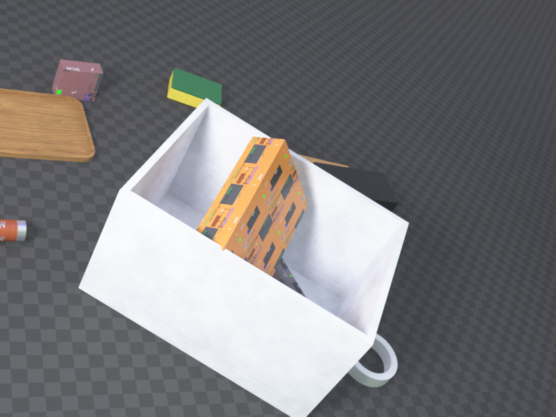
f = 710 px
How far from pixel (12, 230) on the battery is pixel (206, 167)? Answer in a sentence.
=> The Euclidean distance from pixel (12, 230) on the battery to pixel (206, 167) measures 34.6 centimetres.
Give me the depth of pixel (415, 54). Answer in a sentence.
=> Pixel (415, 54) sits 225 centimetres from the camera.
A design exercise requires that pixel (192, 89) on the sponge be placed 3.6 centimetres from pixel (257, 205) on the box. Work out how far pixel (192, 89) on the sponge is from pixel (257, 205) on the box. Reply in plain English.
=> Straight-line distance, pixel (192, 89) on the sponge to pixel (257, 205) on the box: 57.7 centimetres.
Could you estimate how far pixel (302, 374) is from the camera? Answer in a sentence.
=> Measured from the camera, pixel (302, 374) is 103.5 centimetres away.
